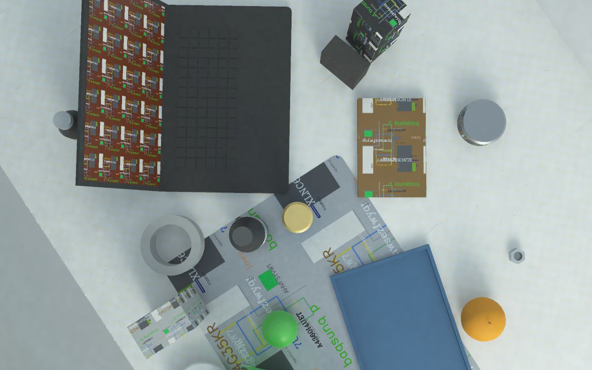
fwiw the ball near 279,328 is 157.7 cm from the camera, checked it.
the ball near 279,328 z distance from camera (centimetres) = 157.7
